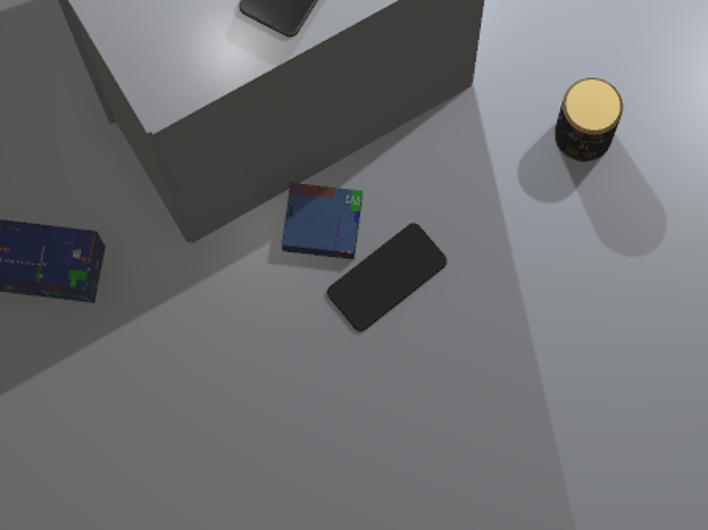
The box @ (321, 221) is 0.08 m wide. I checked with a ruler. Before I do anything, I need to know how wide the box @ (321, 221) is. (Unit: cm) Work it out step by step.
Physical size = 8.0 cm (your figure)
Answer: 8.0 cm
